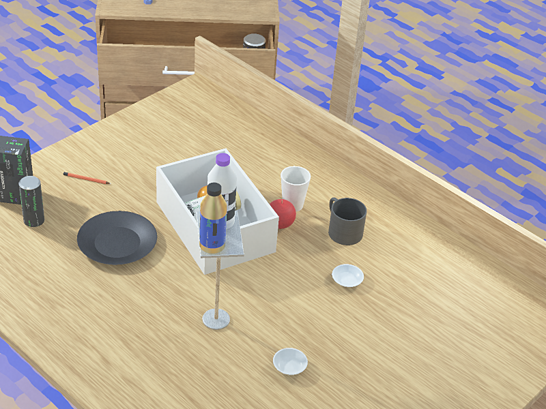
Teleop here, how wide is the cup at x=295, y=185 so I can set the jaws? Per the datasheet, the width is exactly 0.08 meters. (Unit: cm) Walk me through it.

True size = 8.0 cm, as given
So the width is 8.0 cm.
